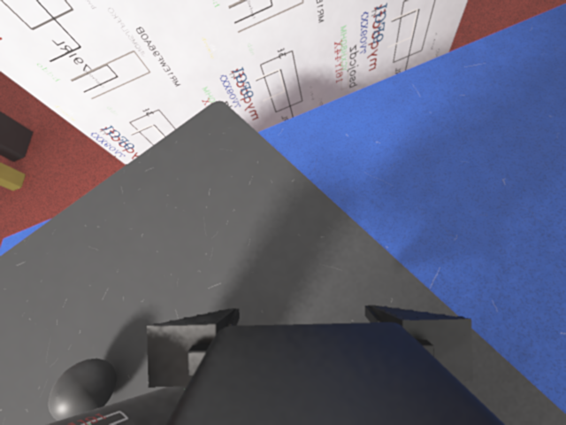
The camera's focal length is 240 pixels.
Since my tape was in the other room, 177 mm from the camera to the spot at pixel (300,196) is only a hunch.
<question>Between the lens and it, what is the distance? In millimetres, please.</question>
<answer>Approximately 234 mm.</answer>
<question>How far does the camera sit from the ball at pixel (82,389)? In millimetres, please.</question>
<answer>Approximately 169 mm.</answer>
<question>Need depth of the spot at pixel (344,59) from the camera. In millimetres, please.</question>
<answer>Approximately 564 mm.</answer>
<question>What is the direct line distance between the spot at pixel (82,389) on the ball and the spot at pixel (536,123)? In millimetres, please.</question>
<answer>Approximately 418 mm.</answer>
